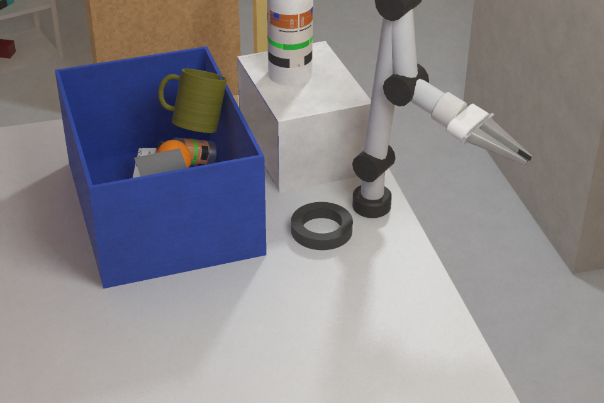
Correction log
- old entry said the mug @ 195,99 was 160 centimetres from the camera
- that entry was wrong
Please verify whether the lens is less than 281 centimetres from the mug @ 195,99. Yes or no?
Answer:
yes
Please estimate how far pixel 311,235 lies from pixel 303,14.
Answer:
42 centimetres
